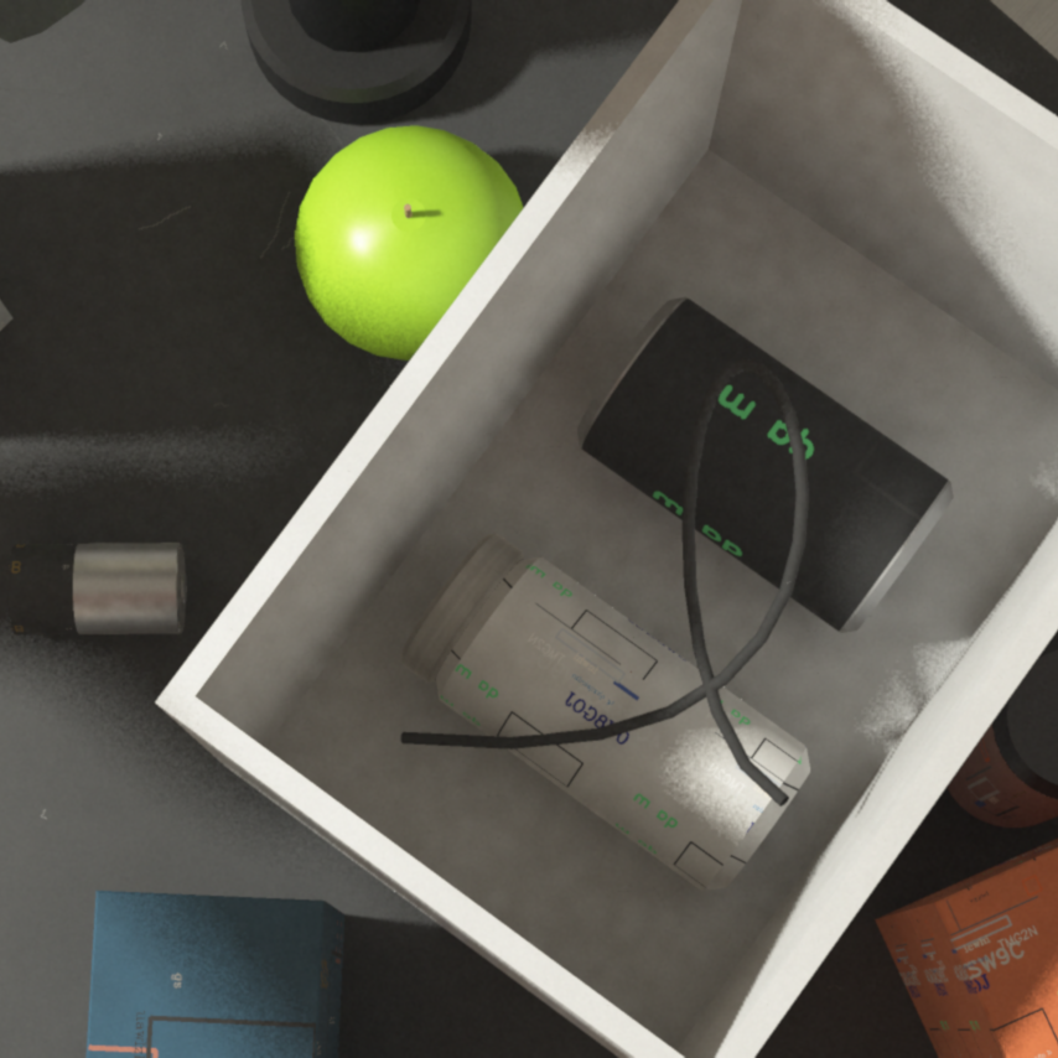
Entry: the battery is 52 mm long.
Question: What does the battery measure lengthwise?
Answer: 52 mm

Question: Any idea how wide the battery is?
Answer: 26 mm

